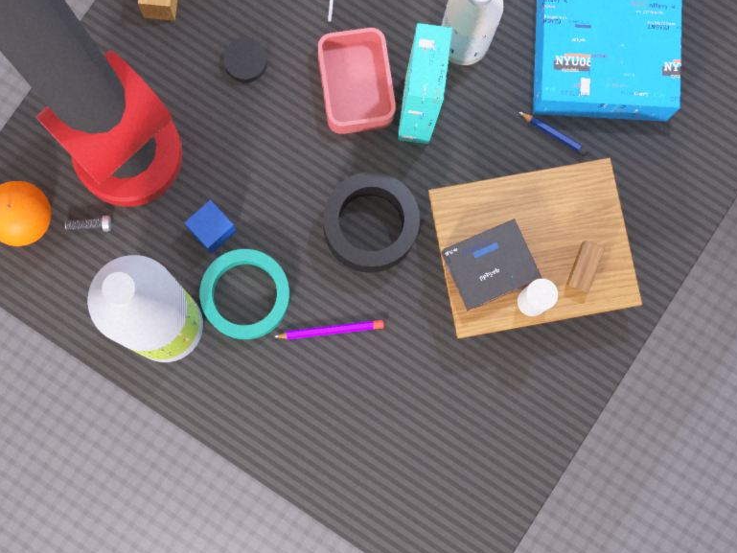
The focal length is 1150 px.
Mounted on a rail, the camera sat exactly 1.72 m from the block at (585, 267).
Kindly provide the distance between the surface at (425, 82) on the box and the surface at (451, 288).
I get 0.32 m.
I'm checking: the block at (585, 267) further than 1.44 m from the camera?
yes
